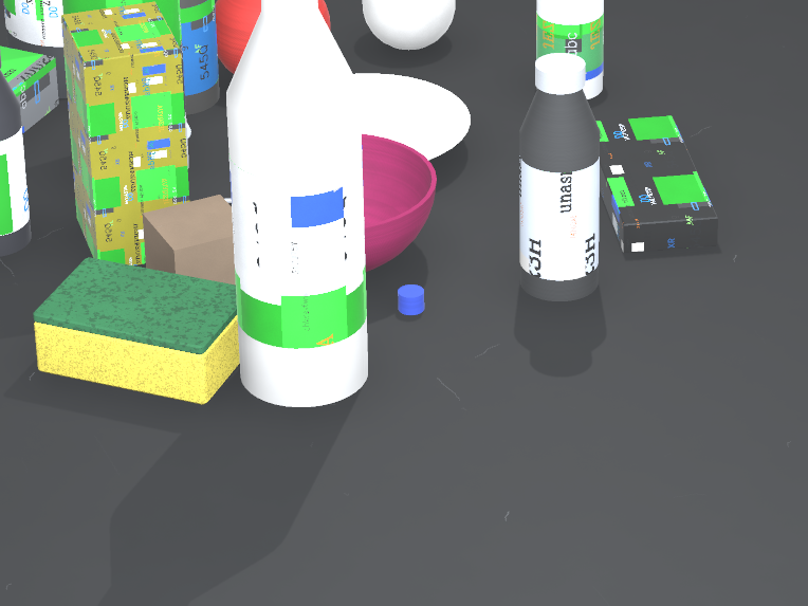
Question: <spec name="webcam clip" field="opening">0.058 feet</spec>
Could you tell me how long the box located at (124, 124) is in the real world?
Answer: 0.5 feet

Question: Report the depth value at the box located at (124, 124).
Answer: 6.2 feet

